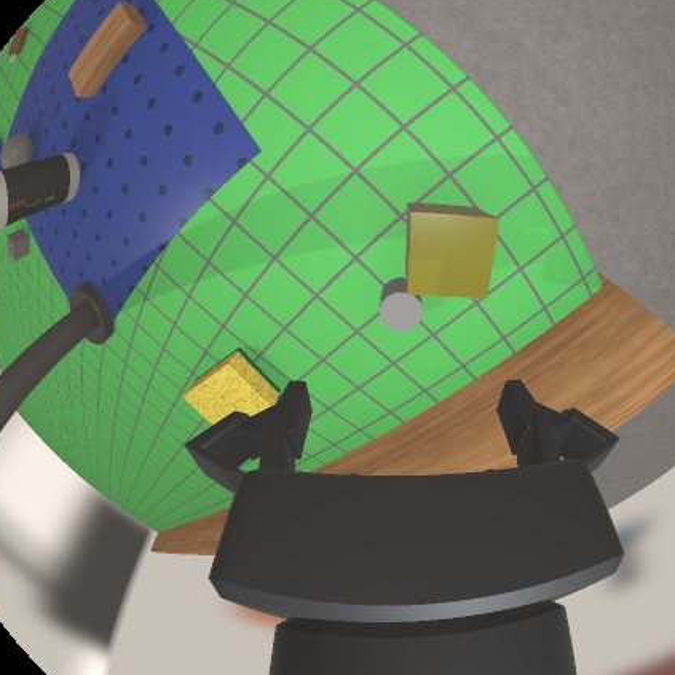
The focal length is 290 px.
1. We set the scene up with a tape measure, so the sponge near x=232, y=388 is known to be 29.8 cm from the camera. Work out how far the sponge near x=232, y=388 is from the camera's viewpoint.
That's 29.8 cm.
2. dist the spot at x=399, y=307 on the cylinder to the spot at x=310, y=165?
13.1 cm
